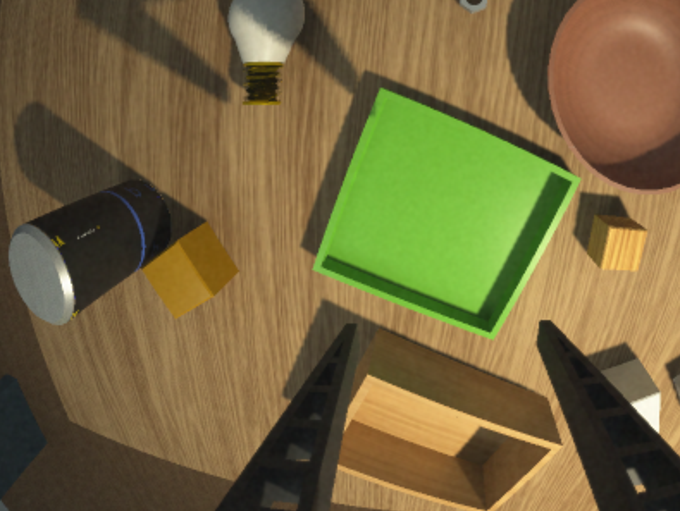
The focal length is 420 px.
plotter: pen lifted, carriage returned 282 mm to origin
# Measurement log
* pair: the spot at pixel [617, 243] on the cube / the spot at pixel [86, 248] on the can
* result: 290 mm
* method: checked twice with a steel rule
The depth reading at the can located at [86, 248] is 201 mm.
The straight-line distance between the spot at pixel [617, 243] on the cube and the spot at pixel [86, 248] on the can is 290 mm.
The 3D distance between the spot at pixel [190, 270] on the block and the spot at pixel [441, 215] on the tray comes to 153 mm.
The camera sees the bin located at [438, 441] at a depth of 303 mm.
